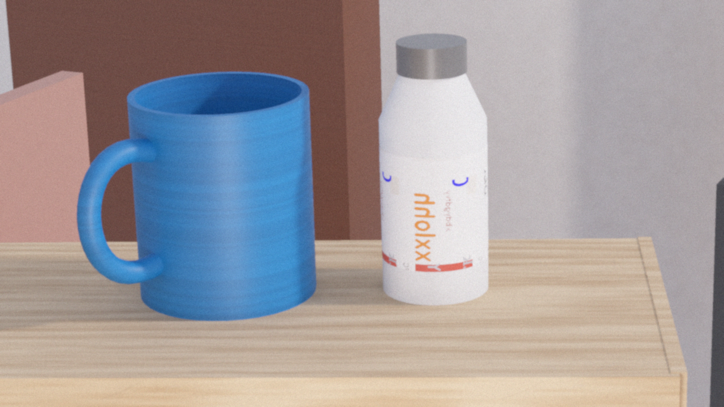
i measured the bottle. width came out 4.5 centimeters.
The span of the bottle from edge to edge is 4.5 centimeters.
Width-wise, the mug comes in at 10.2 centimeters.
